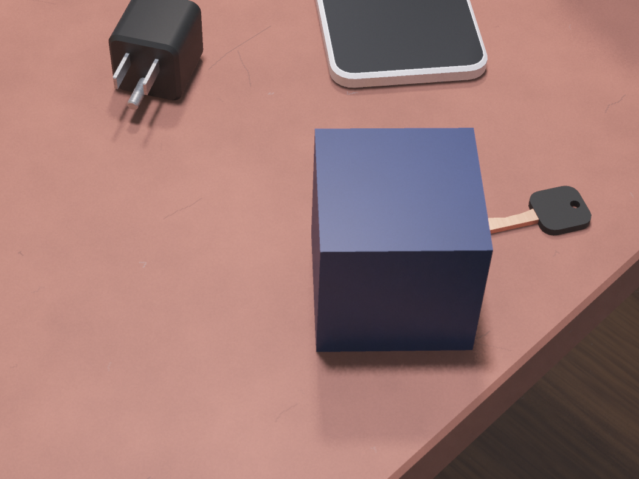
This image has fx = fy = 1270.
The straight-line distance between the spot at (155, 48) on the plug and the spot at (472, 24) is 0.143 meters.
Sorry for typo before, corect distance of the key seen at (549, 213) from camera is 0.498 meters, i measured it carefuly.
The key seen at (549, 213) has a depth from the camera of 0.498 meters.
